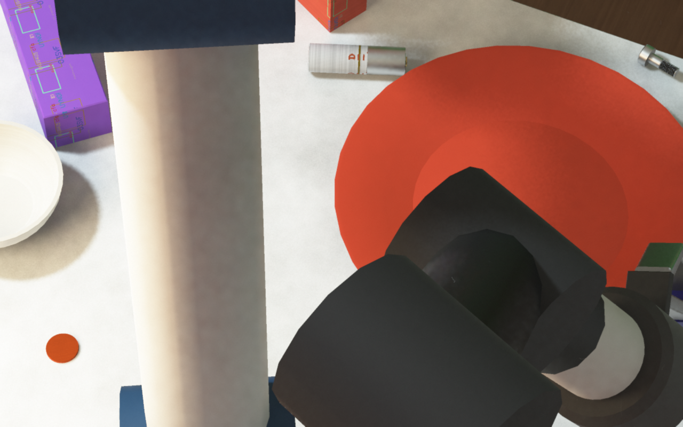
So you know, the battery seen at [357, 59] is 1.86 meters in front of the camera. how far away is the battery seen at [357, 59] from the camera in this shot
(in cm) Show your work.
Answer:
Distance ≈ 186.0 cm, as given
So the depth is 186.0 cm.
